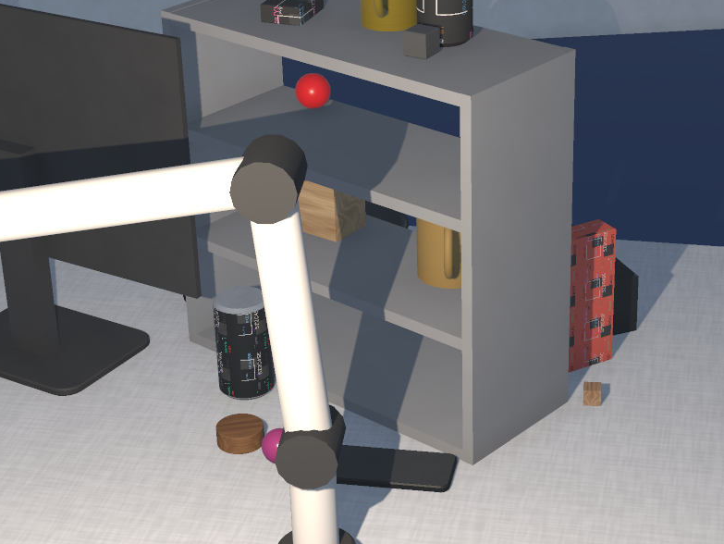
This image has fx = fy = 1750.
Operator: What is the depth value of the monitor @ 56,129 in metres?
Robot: 2.04
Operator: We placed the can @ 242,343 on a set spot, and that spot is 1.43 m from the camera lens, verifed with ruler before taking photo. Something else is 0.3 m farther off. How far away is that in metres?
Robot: 1.73
